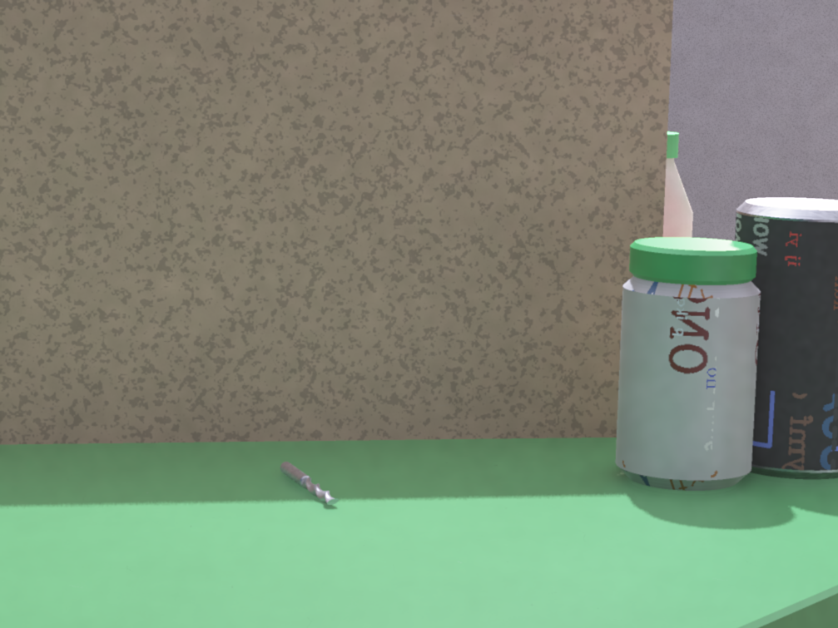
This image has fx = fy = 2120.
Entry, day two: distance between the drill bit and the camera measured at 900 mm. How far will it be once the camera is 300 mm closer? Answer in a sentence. Going by the figure you gave, it's 600 mm.
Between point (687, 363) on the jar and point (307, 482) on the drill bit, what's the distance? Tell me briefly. 171 mm
